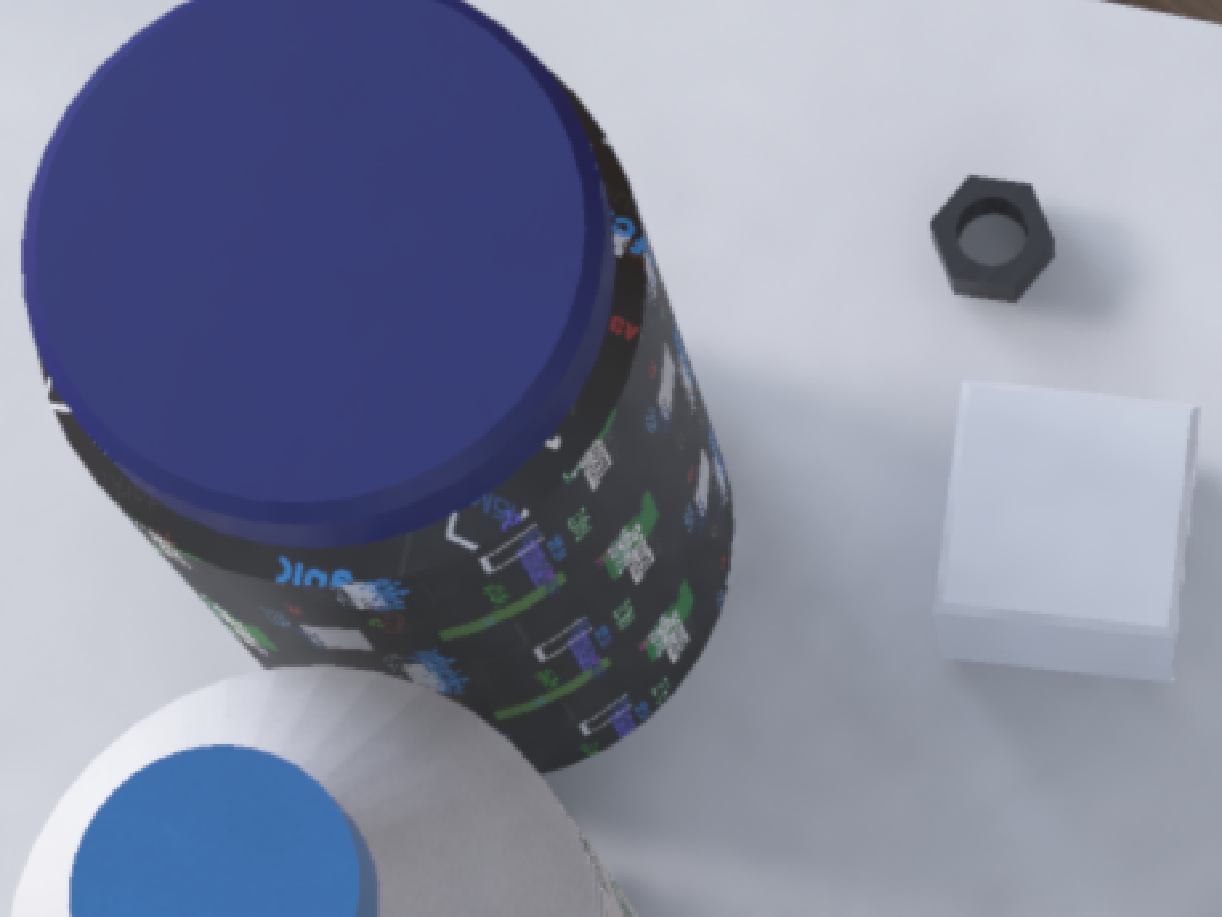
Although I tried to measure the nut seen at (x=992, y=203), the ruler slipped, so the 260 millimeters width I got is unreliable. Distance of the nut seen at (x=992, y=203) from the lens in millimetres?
652
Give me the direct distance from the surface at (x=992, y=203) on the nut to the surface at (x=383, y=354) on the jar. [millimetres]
173
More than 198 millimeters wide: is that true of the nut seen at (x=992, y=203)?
no
